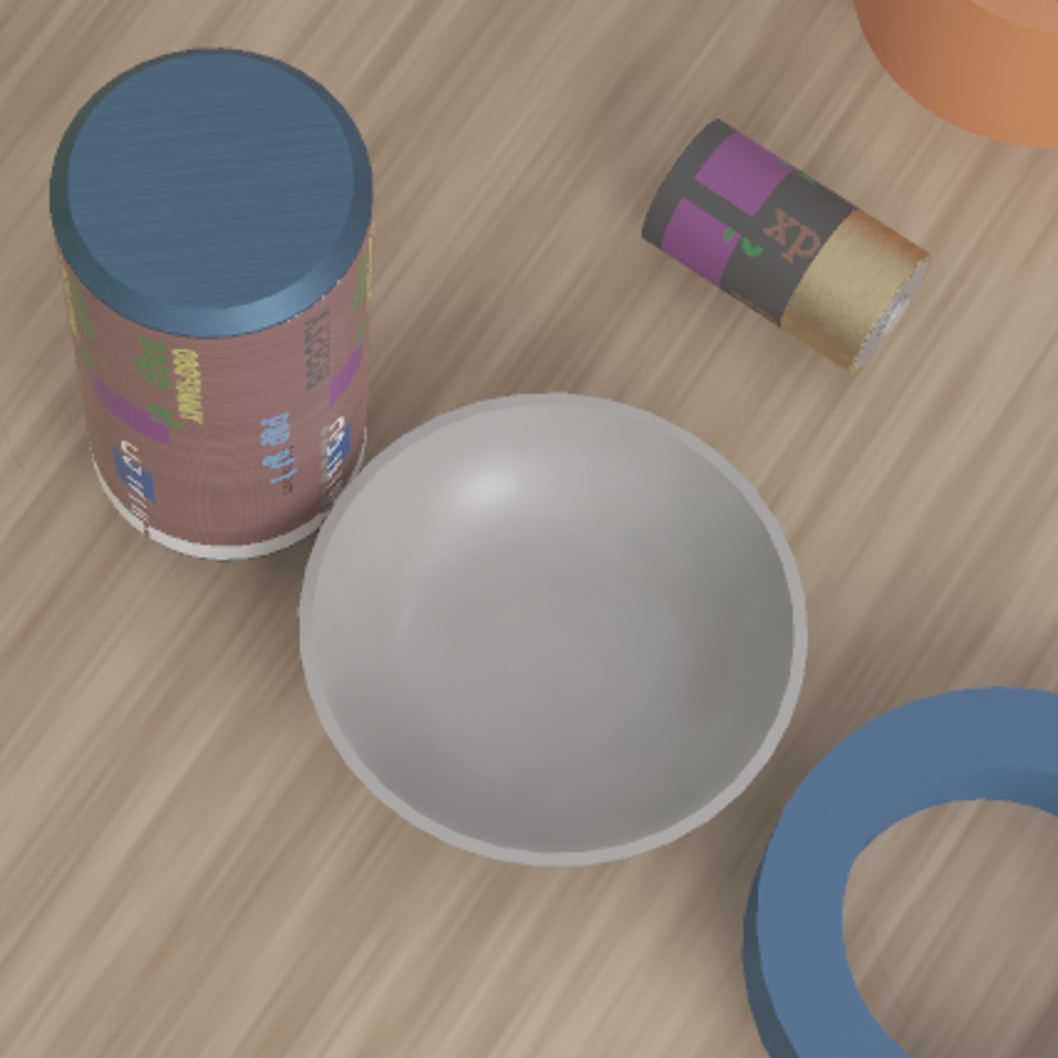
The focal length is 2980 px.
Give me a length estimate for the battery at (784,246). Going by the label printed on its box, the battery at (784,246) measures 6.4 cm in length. 6.4 cm end to end.
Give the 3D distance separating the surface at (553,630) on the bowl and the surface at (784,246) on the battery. It comes to 10.4 cm.
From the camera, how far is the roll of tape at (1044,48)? 69.5 cm.
